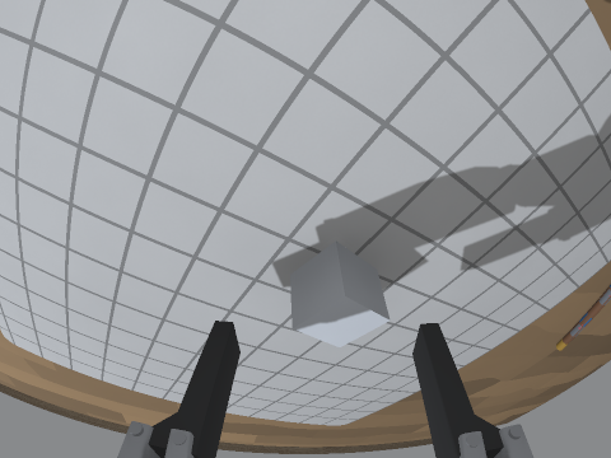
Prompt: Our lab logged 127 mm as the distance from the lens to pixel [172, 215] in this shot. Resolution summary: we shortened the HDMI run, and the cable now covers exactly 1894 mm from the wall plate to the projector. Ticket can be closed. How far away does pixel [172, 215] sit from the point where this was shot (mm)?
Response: 127 mm

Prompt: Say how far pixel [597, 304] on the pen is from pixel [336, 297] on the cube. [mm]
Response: 265 mm

